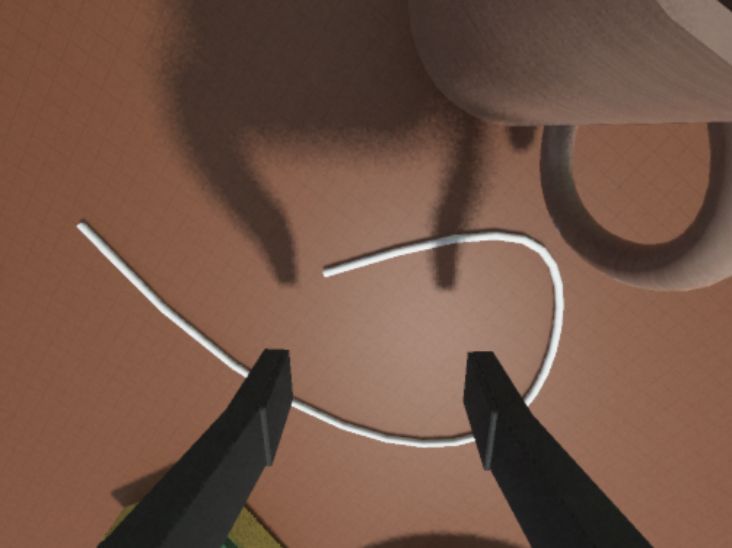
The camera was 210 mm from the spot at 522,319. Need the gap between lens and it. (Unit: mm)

210 mm

